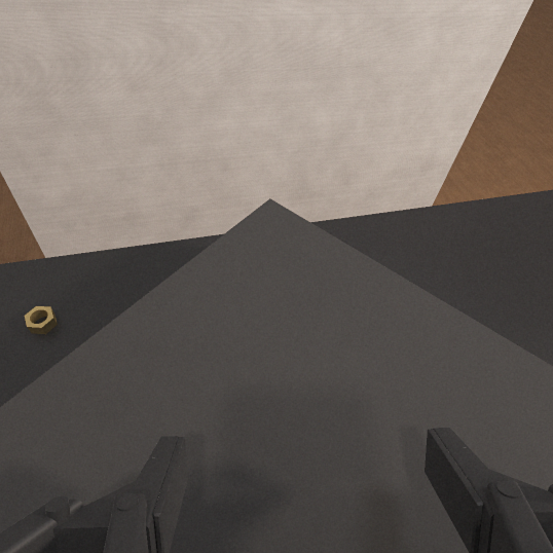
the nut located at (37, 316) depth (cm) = 22
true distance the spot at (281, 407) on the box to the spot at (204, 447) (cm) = 3
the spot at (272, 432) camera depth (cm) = 15
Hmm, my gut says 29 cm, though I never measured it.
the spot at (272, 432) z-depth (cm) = 15
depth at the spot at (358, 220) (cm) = 29
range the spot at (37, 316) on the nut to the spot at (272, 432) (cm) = 15
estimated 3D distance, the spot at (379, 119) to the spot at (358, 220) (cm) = 44
